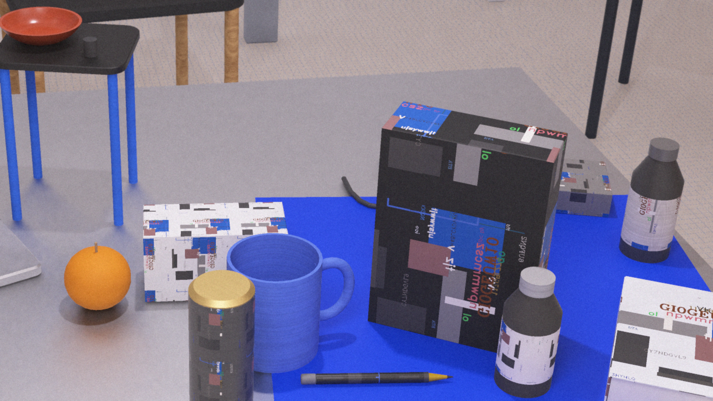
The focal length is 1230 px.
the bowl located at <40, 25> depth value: 1289 mm
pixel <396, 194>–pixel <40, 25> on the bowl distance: 449 mm
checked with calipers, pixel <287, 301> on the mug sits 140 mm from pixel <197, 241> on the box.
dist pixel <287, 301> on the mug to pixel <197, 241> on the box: 140 mm
